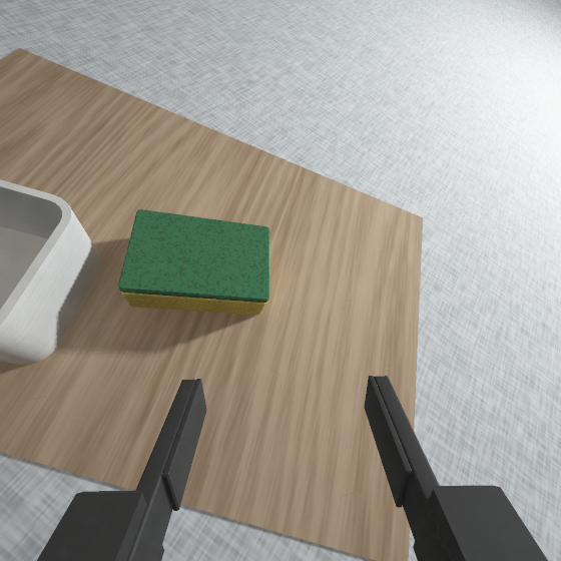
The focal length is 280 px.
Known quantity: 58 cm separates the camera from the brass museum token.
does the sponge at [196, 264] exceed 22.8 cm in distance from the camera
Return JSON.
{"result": false}
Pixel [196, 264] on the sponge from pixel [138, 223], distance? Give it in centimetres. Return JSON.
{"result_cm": 4.9}
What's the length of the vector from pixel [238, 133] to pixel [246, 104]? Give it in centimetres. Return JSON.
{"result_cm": 5.2}
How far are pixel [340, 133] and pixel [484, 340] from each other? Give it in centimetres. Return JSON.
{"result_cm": 27.9}
